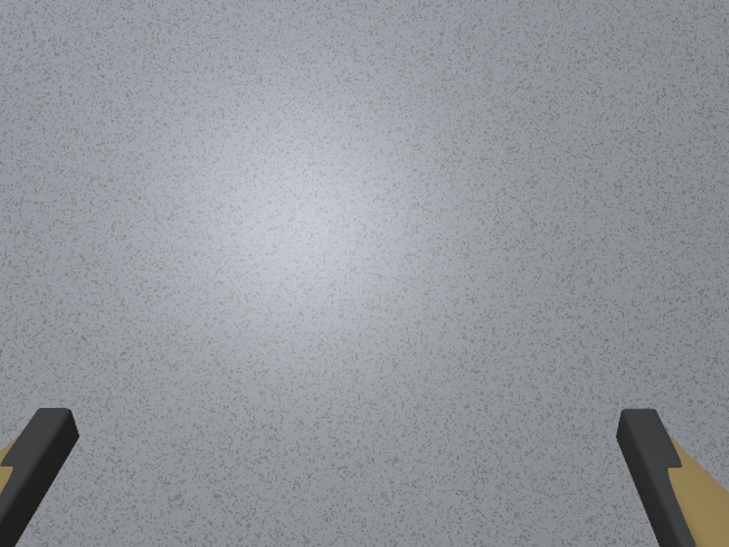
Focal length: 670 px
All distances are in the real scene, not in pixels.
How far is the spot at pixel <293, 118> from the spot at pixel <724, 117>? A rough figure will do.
around 25 centimeters
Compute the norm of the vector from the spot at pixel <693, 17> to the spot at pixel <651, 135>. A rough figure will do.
around 8 centimeters
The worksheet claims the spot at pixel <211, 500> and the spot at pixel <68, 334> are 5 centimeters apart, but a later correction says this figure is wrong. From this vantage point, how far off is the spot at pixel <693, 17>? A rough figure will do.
around 39 centimeters
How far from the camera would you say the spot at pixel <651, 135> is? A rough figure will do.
around 37 centimeters
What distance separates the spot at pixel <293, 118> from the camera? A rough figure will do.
around 38 centimeters
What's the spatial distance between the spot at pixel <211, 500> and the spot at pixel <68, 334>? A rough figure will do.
around 12 centimeters
